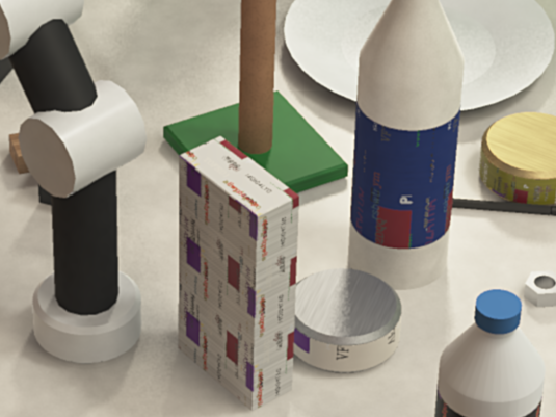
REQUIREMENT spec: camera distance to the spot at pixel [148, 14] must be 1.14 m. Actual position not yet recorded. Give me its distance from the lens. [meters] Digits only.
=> 2.28
